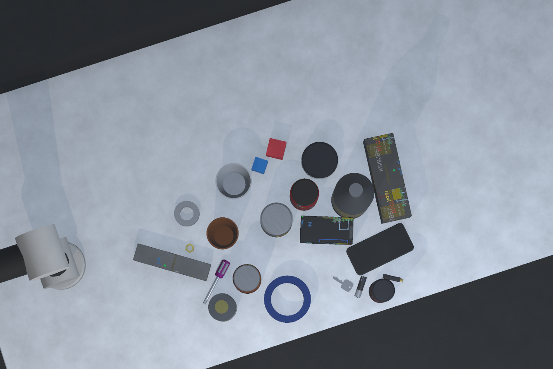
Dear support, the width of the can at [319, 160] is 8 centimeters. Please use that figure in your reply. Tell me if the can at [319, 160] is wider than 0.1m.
no
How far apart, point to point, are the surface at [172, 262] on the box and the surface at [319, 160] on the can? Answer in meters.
0.39
